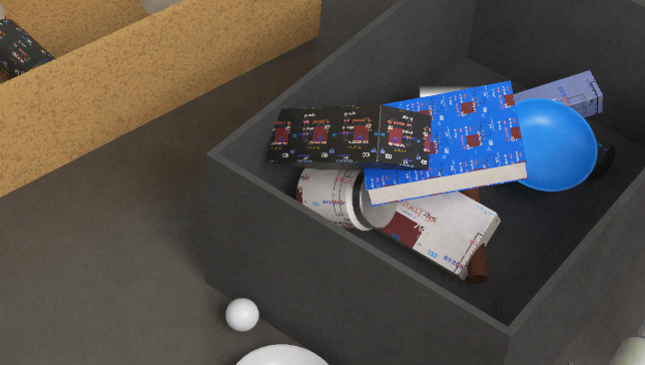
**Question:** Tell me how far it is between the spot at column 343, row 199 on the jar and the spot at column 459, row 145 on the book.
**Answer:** ~0.5ft.

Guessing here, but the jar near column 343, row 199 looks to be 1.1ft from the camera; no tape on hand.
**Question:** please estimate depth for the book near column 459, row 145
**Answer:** ~4.9ft.

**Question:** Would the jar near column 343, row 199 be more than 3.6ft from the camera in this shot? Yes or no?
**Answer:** Yes.

